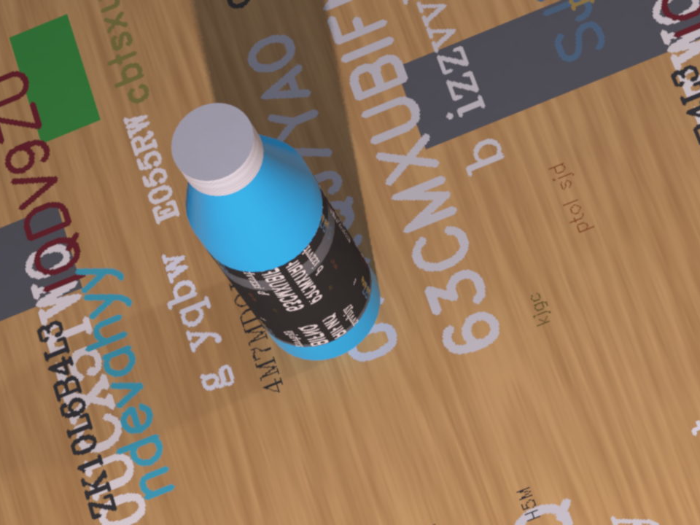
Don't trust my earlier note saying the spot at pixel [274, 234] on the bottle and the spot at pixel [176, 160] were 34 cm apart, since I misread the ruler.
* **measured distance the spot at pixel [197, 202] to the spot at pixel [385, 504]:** 15 cm
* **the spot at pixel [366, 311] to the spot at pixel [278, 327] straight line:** 4 cm
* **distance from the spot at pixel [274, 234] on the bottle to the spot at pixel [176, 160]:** 5 cm
